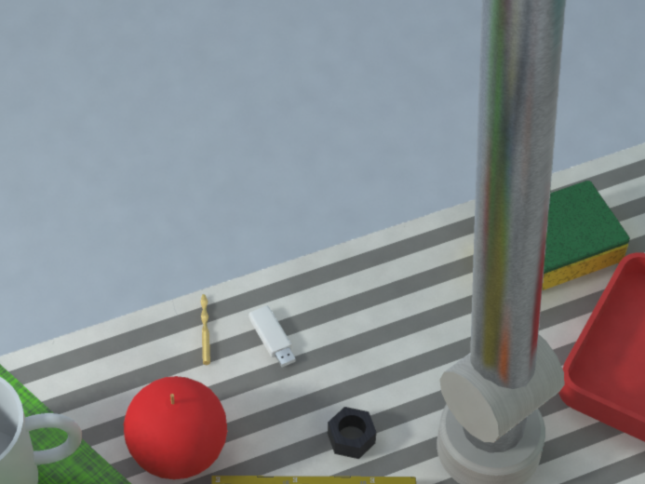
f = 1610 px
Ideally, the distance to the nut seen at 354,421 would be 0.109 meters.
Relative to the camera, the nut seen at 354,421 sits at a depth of 1.207 meters.
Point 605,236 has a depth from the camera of 1.288 meters.
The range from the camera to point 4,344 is 2.367 meters.
